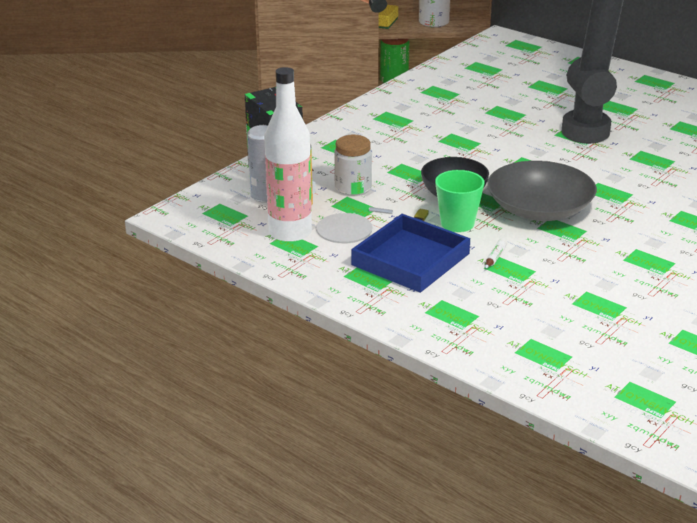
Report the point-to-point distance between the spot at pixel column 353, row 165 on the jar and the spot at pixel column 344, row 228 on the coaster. ~0.13 metres.
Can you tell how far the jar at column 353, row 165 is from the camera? ~2.16 metres.
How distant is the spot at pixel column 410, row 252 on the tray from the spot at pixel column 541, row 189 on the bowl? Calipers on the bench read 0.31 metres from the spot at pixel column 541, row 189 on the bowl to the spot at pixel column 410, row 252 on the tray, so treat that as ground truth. 0.31 metres.
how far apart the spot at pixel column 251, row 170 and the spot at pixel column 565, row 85 ~0.78 metres.
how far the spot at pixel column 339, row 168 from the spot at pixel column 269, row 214 ~0.18 metres.
